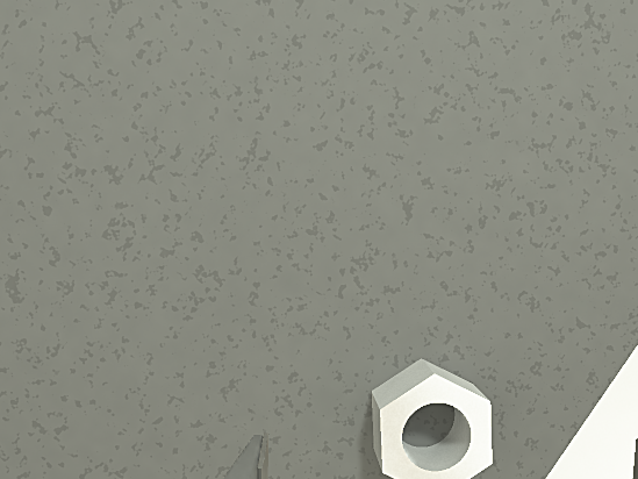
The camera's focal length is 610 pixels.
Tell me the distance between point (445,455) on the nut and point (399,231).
About 3.2 in.
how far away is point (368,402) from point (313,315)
About 1.5 in.
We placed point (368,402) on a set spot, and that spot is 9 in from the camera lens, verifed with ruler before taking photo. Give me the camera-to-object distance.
9 in.
